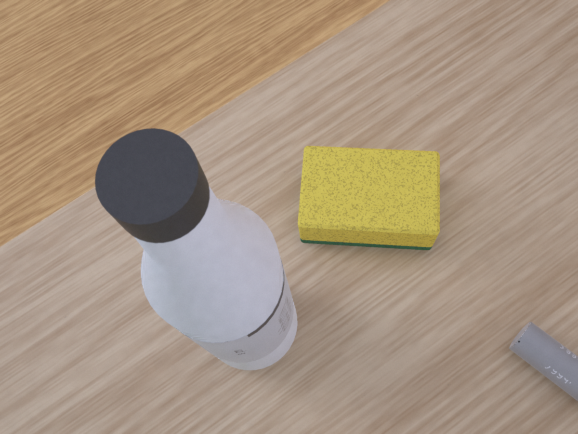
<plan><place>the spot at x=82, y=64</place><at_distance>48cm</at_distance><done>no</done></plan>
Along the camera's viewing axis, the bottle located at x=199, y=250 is 20cm out.
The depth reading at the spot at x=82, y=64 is 120cm.
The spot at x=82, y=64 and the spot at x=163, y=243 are 112cm apart.
